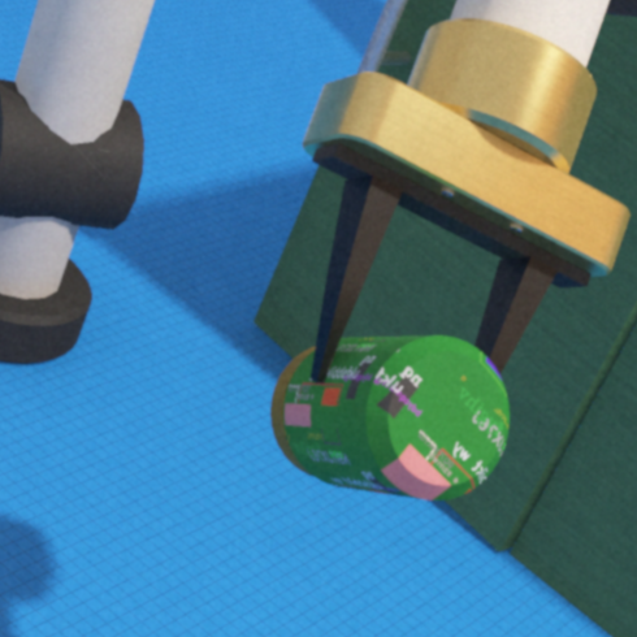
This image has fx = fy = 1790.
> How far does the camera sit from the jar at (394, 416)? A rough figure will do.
26 in.
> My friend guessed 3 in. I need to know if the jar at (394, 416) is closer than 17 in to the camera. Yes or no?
No.
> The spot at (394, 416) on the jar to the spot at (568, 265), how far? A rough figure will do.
5 in.
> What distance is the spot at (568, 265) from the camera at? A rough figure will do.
29 in.
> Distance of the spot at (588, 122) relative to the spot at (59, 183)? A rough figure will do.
12 in.
